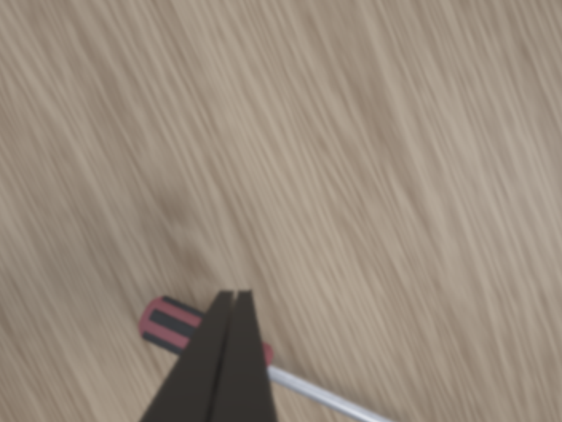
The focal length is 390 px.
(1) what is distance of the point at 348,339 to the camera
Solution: 20 centimeters.
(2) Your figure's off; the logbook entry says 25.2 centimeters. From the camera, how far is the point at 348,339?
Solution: 25.2 centimeters.
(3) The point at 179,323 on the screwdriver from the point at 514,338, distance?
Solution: 20.1 centimeters.
